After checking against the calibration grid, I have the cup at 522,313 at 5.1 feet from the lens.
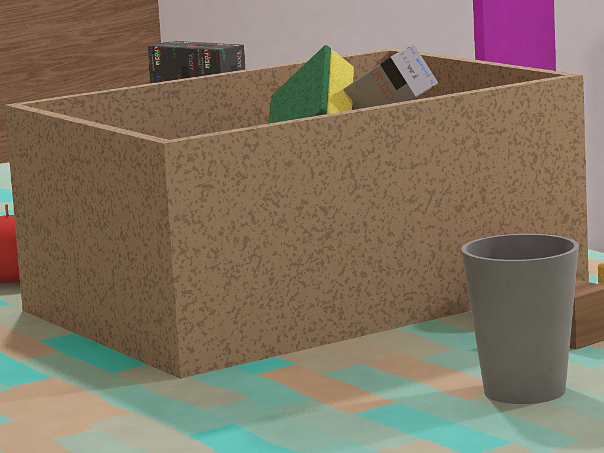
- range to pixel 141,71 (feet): 22.7
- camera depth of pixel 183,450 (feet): 5
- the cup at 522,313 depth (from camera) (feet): 5.1
